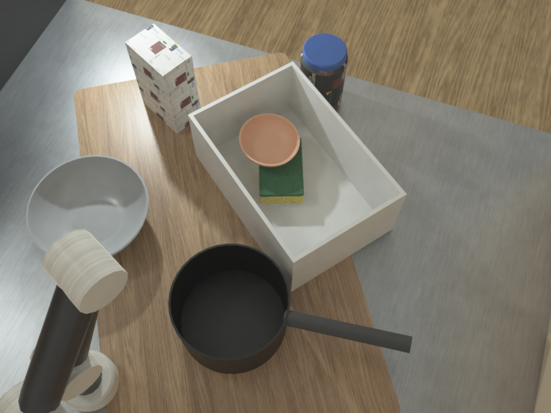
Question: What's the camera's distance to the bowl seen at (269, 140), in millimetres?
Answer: 1023

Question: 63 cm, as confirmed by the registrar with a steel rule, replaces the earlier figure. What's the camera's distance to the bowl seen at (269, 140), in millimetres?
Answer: 630

